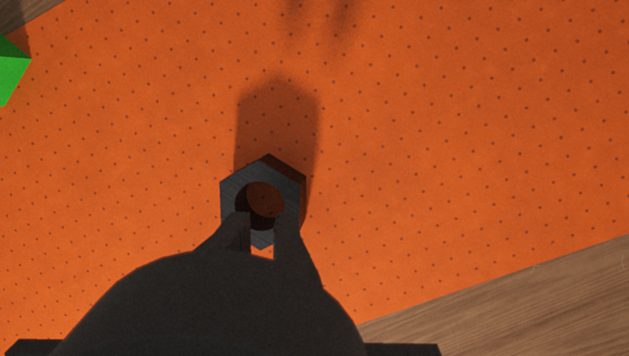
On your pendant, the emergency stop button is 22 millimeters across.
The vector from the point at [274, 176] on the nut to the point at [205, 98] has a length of 55 millimeters.
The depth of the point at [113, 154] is 220 millimeters.
